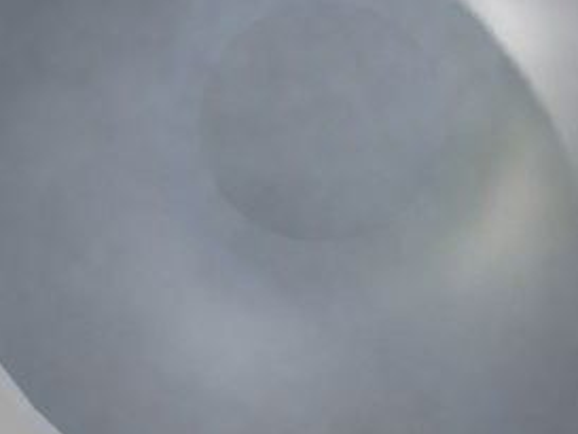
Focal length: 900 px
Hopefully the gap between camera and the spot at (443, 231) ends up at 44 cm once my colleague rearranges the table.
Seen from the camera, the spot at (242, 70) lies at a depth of 21.7 cm.
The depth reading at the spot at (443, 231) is 23.1 cm.
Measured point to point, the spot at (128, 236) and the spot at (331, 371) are 6 cm apart.
